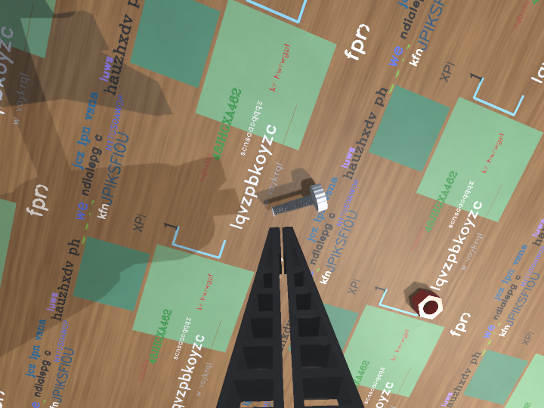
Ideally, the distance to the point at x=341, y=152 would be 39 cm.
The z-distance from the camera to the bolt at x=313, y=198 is 21 cm.
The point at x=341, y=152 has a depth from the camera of 21 cm.
